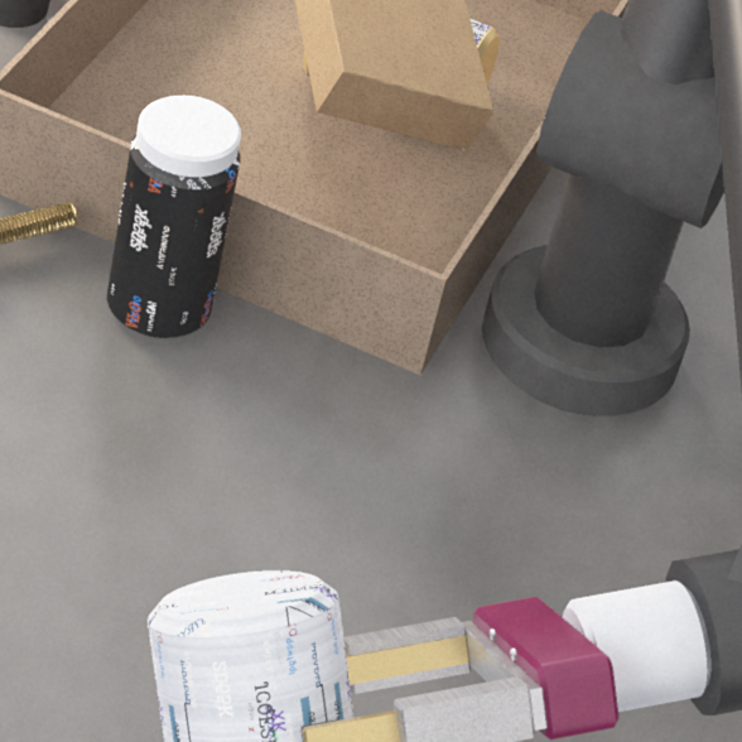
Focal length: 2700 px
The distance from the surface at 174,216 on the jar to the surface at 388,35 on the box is 0.23 meters.
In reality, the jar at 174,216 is 0.06 meters wide.
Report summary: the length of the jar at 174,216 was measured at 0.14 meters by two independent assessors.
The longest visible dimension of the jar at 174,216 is 0.14 meters.
